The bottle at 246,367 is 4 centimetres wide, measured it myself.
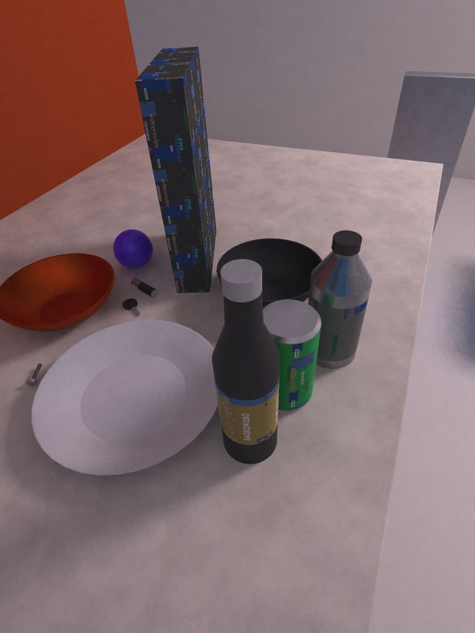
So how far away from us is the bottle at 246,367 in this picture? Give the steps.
Physical span ~ 4.0 cm (given)
Edge pixels: (212, 361), (279, 361)
Span in pixels = 279 - 212 = 67 px
Focal length ~ 390 px
Distance from the camera = focal length * physical span / span in pixels = 390 * 4.0 / 67 = 23.3 cm
